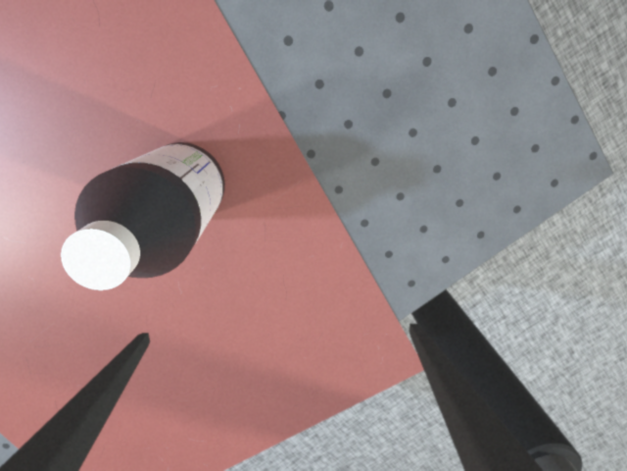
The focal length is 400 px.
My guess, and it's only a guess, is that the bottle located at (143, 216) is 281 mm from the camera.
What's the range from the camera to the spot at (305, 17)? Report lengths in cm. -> around 30.9 cm
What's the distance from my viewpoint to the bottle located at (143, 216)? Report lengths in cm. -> around 20.7 cm
